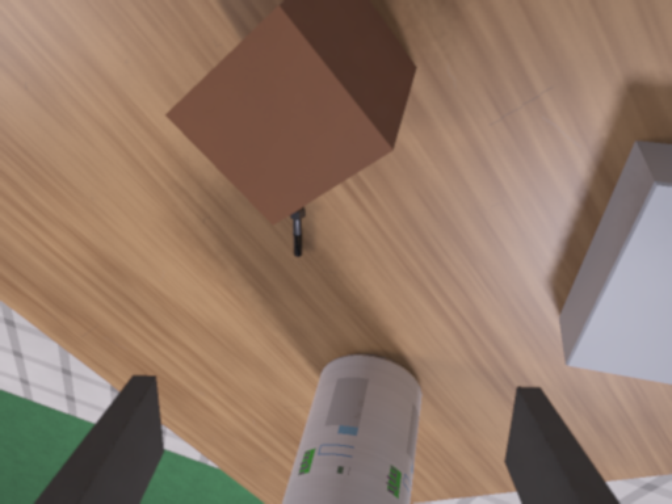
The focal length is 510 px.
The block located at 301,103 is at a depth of 5 inches.
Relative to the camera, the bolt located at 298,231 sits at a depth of 8 inches.
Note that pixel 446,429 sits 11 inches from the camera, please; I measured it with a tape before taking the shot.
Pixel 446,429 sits 11 inches from the camera.
